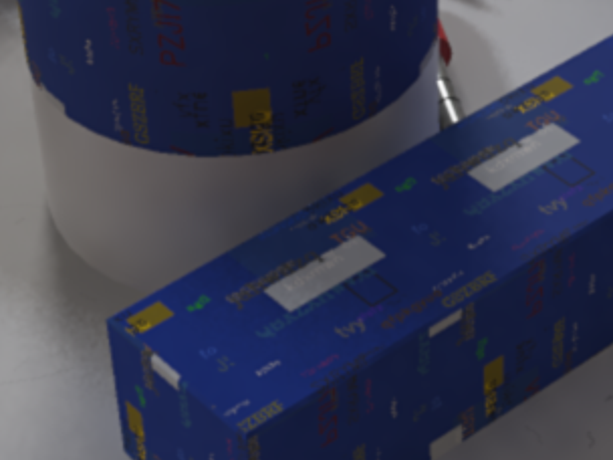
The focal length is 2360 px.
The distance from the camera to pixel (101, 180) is 48.5cm.
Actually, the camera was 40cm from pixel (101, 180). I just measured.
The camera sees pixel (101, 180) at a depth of 40cm.
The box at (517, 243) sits 37.1cm from the camera.
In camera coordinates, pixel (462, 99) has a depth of 45cm.
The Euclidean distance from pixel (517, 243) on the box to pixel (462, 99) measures 8.3cm.
